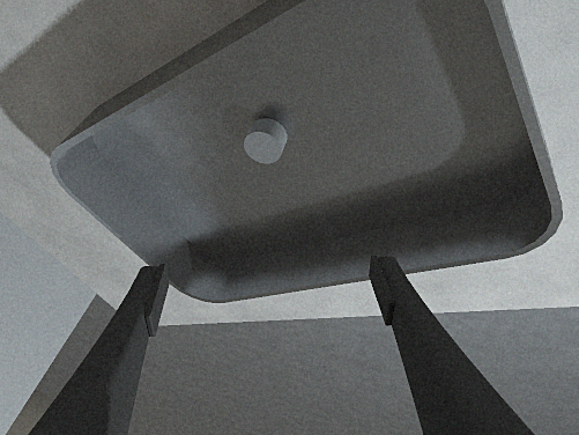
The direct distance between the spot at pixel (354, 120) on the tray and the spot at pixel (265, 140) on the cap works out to 5.8cm.
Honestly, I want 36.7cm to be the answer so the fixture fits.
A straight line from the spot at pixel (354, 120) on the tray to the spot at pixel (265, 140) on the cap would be 5.8cm long.
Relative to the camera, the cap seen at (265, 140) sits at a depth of 28.2cm.
